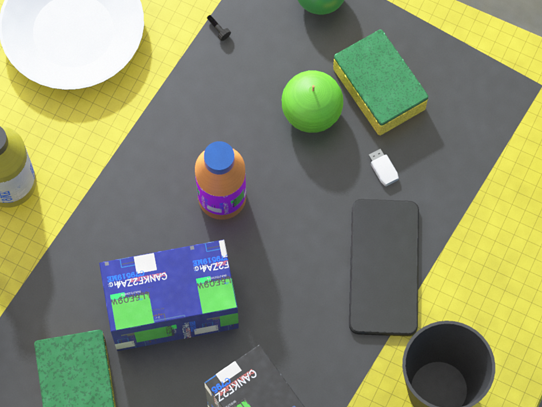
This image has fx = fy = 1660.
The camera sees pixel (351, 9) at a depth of 6 feet.
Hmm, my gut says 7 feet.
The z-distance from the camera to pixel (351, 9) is 6 feet.
